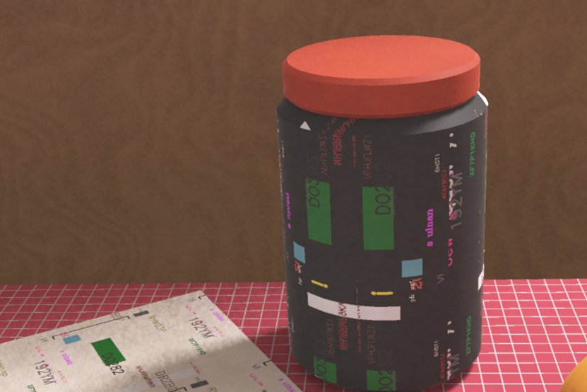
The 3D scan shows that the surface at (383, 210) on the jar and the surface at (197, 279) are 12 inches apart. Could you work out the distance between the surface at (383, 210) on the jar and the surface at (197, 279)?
12 inches.
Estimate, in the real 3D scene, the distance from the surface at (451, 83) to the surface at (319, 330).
About 4.6 inches.
